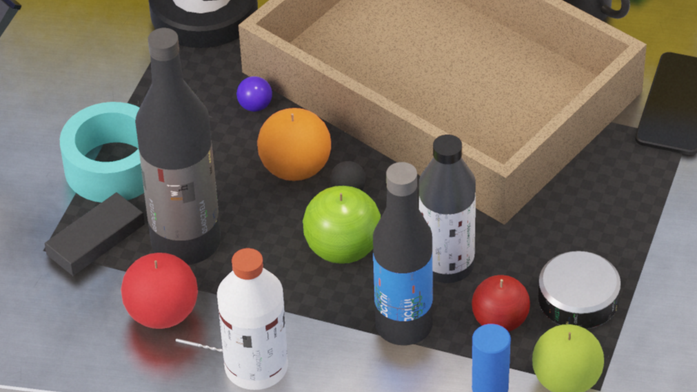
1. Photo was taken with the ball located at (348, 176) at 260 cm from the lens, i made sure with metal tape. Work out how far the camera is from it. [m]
2.6 meters
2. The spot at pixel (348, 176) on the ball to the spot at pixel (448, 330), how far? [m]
Approximately 0.22 meters
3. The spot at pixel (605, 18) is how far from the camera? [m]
Approximately 2.81 meters
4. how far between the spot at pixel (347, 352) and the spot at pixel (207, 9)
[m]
Approximately 0.5 meters
